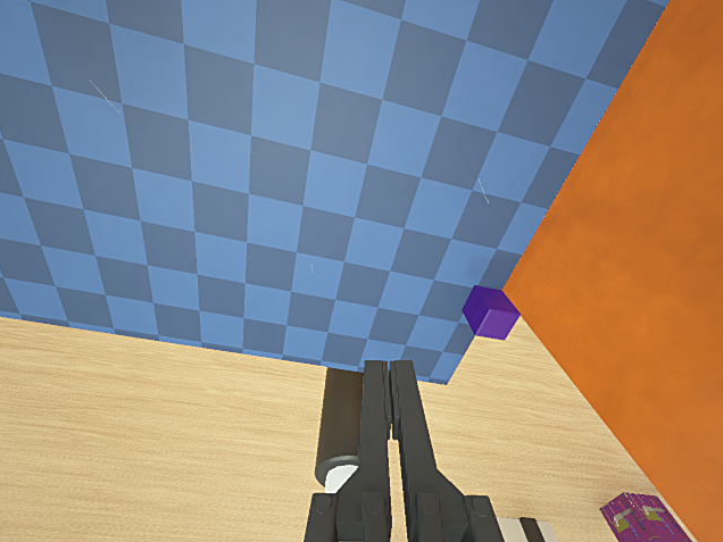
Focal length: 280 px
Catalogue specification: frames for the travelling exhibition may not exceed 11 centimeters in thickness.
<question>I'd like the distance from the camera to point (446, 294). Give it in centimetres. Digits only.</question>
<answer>24.6</answer>
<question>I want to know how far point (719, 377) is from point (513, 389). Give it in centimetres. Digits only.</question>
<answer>117.5</answer>
